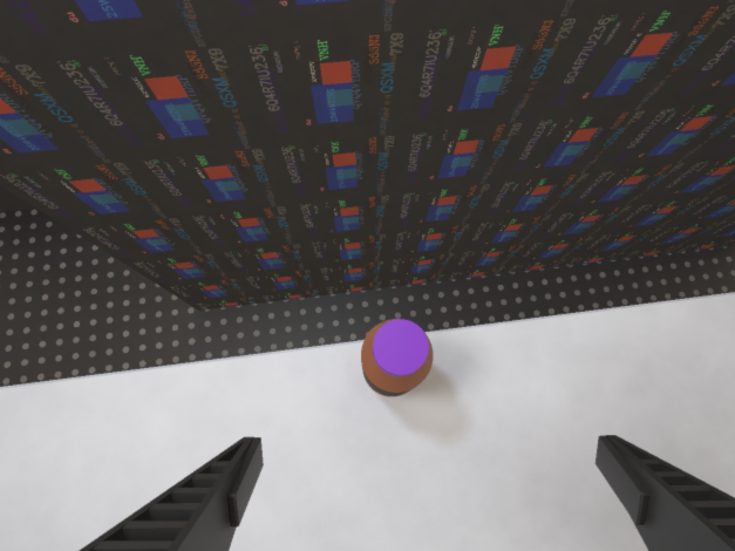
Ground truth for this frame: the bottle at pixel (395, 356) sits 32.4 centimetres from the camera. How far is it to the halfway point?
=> 16.2 centimetres.
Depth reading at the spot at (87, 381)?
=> About 45.9 centimetres.
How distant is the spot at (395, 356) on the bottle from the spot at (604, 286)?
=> About 160.5 centimetres.
